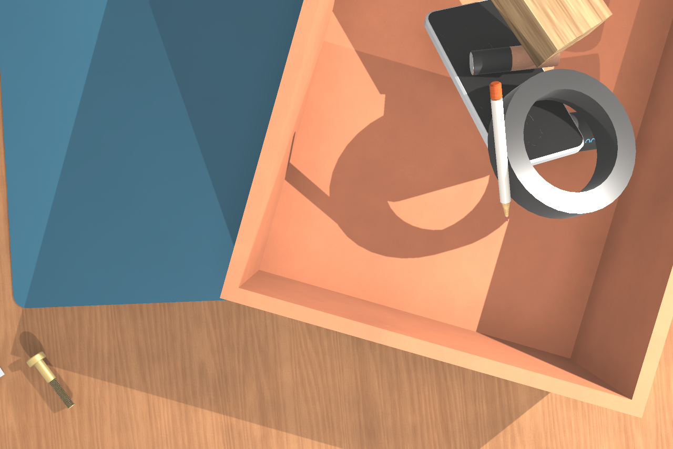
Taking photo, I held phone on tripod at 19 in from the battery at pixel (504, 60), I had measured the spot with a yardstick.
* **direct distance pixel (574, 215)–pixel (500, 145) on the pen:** 3 in
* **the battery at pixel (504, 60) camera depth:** 19 in
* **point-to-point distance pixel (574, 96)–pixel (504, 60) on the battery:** 2 in
